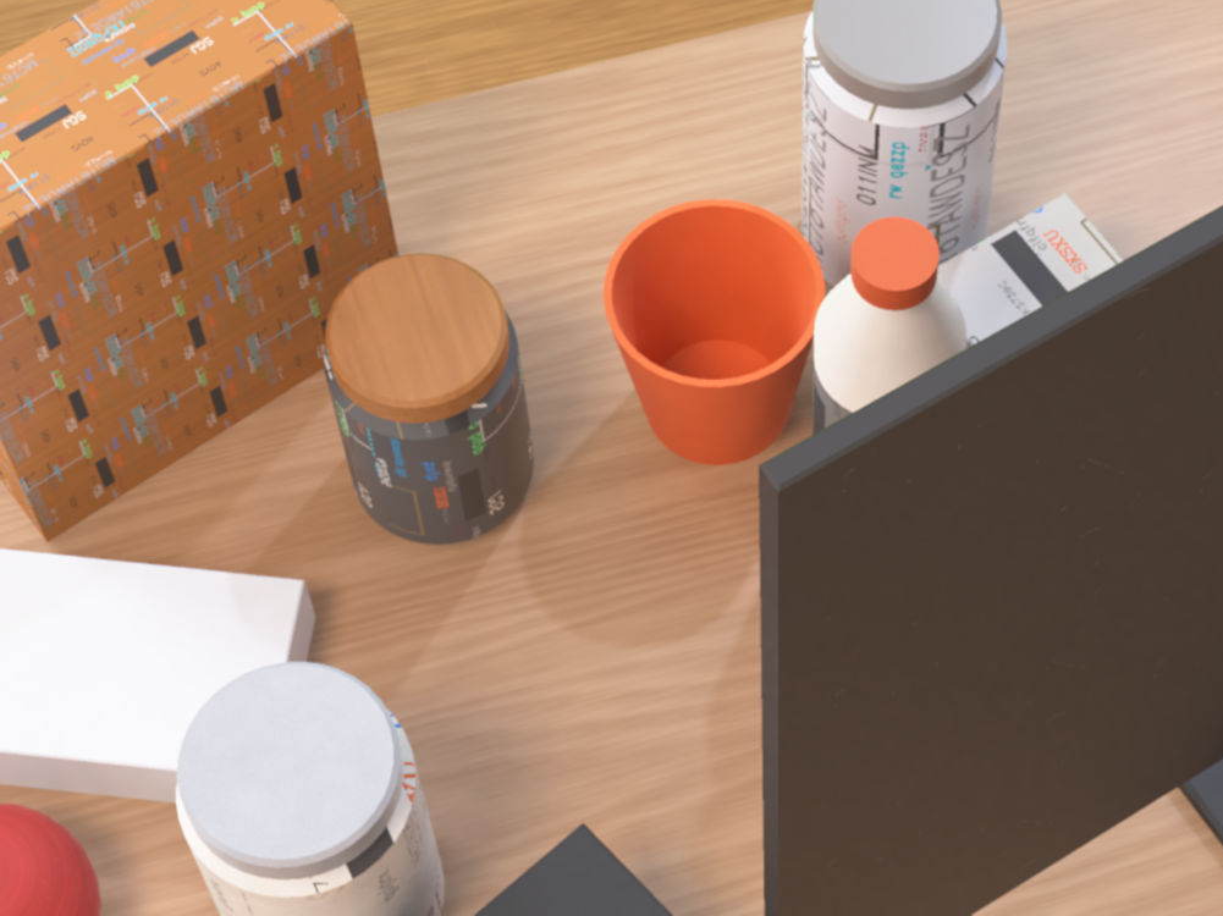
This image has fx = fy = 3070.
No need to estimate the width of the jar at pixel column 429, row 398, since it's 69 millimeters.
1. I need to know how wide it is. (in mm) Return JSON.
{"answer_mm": 69}
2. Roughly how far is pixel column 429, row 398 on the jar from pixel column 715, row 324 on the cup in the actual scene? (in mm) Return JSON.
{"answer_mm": 162}
